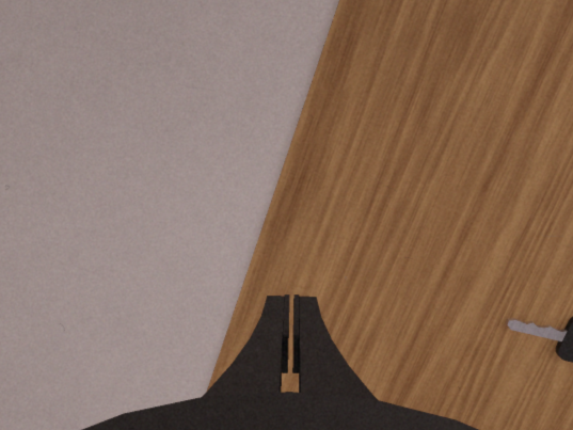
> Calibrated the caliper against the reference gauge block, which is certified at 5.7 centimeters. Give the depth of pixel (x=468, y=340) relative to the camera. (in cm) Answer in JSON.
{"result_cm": 27.5}
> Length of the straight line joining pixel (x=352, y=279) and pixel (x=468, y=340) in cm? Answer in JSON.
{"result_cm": 7.2}
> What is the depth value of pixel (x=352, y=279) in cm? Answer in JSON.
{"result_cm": 25.8}
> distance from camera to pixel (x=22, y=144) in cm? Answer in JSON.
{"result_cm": 22.6}
